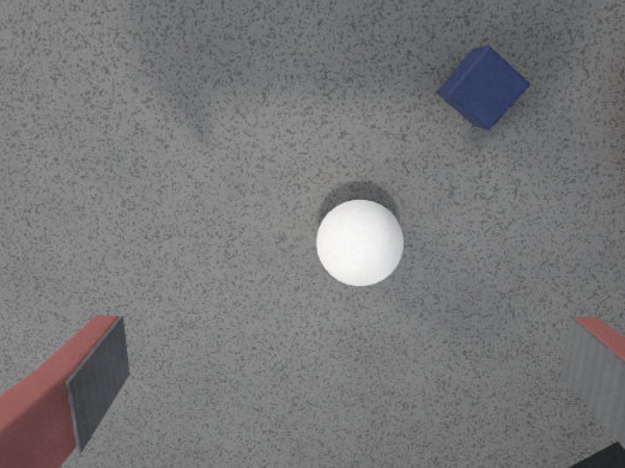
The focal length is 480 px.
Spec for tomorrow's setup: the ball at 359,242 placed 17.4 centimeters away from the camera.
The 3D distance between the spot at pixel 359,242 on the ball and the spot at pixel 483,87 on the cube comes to 8.7 centimeters.
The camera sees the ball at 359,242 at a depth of 21.9 centimeters.
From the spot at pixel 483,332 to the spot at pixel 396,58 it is 15.8 centimeters.
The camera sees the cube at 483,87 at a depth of 21.3 centimeters.
